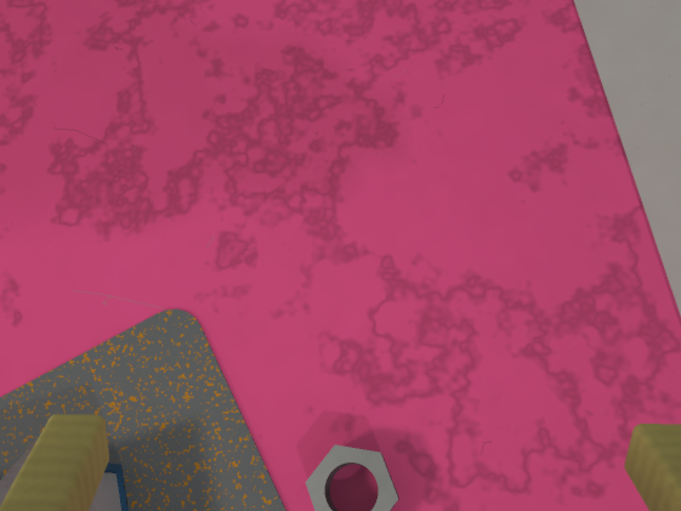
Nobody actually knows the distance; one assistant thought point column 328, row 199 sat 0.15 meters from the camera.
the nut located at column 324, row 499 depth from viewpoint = 0.221 meters
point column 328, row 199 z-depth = 0.268 meters
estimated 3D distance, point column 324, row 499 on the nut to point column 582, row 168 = 0.149 meters
